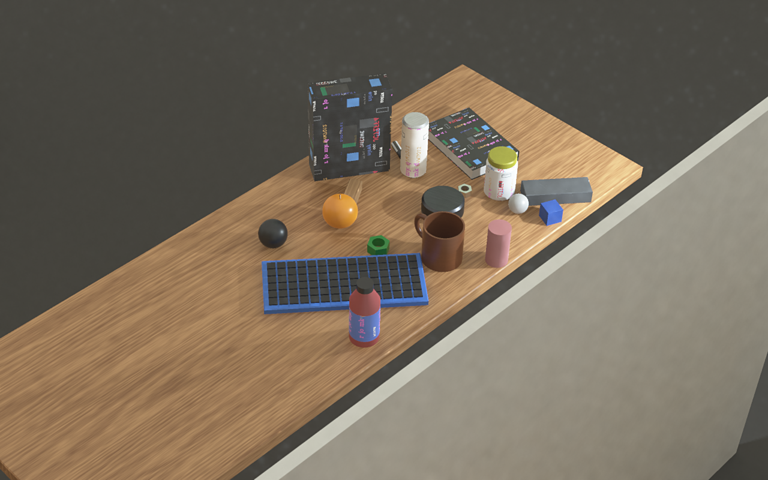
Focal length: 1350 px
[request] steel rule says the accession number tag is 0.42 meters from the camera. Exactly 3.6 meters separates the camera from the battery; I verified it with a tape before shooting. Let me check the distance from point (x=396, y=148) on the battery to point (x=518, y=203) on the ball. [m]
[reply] 0.39
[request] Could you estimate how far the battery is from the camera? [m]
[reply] 3.6
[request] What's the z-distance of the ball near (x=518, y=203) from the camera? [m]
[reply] 3.41
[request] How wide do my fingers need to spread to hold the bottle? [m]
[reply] 0.07
